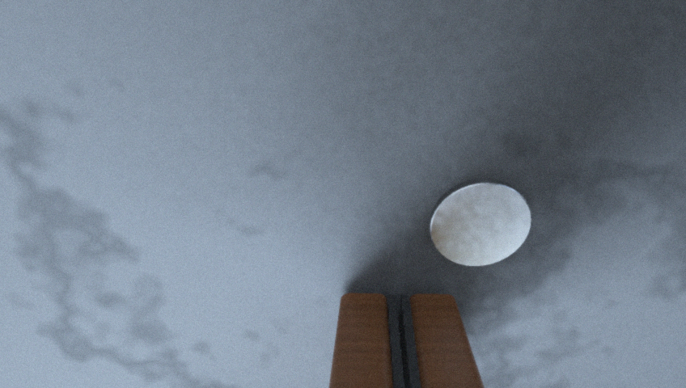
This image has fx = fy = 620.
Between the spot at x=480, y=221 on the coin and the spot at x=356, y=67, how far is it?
Around 0.037 meters
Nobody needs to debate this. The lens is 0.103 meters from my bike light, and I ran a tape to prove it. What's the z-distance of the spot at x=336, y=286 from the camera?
Around 0.123 meters
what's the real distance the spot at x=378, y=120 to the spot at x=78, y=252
Around 0.062 meters
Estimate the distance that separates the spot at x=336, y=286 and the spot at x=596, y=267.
Around 0.051 meters
